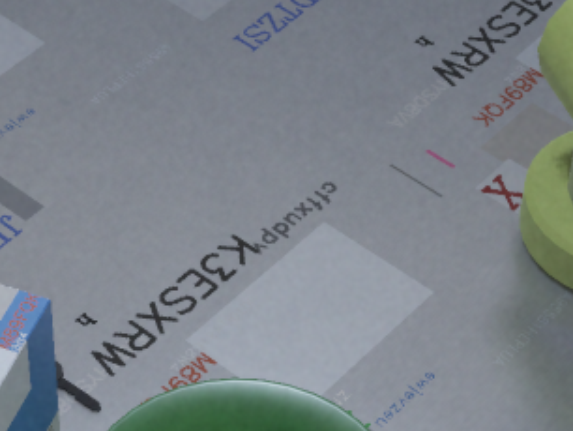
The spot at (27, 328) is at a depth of 1080mm.
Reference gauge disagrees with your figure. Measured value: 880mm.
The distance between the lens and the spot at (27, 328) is 880mm.
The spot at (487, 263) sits 1089mm from the camera.
